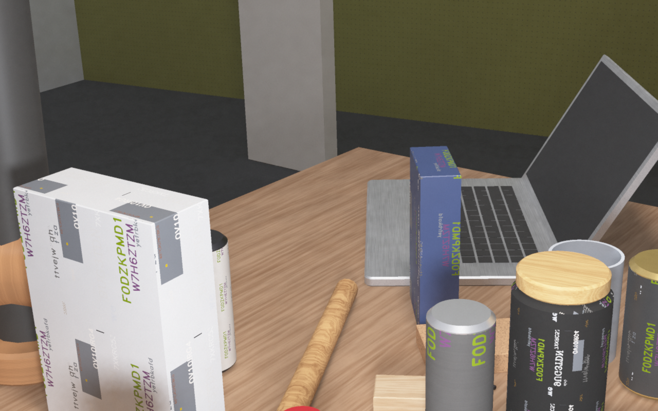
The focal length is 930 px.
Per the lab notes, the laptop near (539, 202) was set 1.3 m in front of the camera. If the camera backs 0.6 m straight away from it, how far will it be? 1.9 m.
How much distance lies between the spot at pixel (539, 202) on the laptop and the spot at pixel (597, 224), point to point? About 0.219 m.
